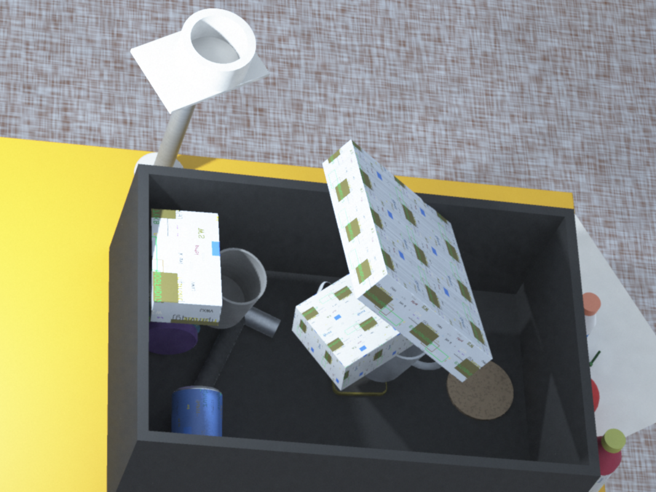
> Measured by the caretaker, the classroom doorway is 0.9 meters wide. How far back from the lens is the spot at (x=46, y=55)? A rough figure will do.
4.5 meters
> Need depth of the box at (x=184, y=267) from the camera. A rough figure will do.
3.2 meters
